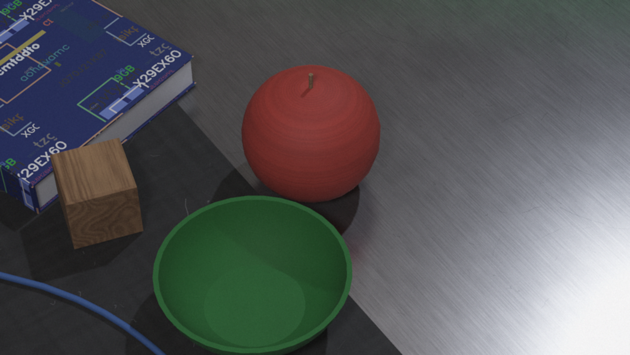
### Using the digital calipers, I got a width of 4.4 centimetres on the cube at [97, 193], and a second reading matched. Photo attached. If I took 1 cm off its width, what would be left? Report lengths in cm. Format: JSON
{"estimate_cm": 3.4}

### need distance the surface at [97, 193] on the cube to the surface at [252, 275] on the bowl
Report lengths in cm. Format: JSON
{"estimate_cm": 10.1}

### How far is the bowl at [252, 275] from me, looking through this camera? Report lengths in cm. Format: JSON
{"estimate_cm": 79.6}

